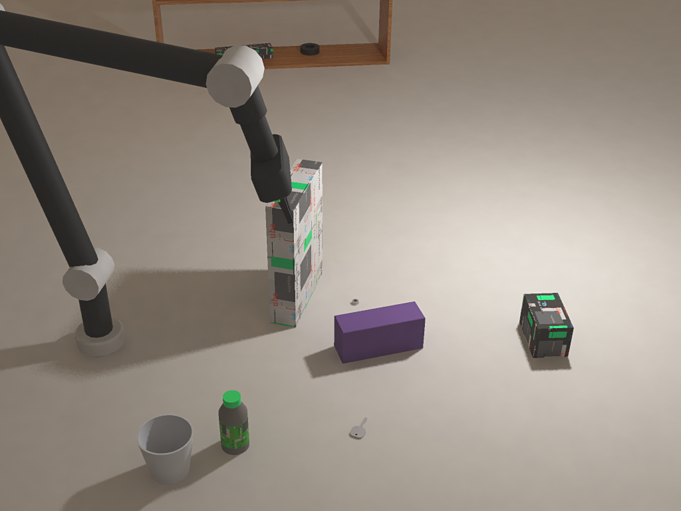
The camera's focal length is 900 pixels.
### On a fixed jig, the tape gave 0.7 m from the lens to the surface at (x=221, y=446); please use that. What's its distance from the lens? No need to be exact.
0.7 m

